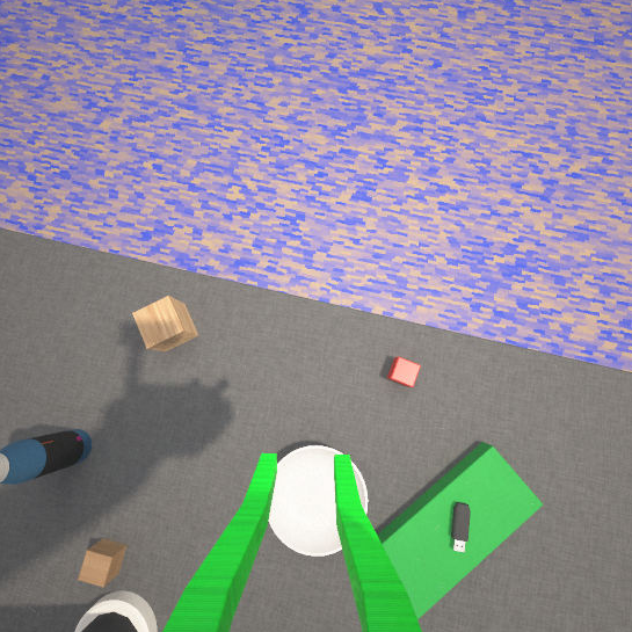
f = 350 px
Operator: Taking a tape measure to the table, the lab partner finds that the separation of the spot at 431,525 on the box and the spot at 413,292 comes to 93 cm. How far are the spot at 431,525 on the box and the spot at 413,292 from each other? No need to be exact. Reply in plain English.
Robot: Going straight from the spot at 431,525 on the box to the spot at 413,292 covers 93 cm.
